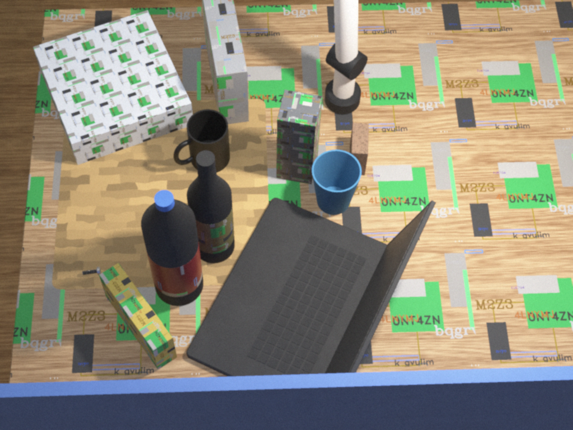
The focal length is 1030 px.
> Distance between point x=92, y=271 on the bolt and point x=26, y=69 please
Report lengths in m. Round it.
1.4 metres.
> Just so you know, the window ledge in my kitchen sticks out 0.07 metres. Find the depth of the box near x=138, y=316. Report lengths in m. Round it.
1.7 metres.
